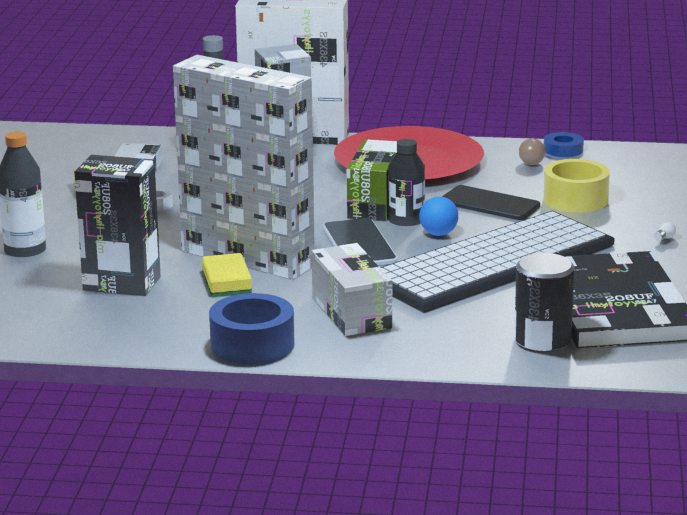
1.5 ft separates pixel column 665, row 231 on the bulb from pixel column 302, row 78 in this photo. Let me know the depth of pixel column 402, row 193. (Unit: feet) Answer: 7.3
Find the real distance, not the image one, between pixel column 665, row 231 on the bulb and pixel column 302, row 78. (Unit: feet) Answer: 1.5
